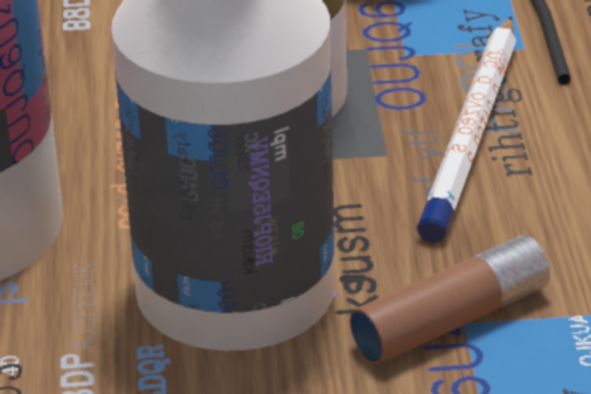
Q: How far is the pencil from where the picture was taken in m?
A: 0.749 metres.
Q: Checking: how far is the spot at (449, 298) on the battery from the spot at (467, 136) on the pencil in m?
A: 0.098 metres.
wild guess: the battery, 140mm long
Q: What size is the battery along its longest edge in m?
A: 0.067 metres.
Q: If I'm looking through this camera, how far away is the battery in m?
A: 0.67 metres.
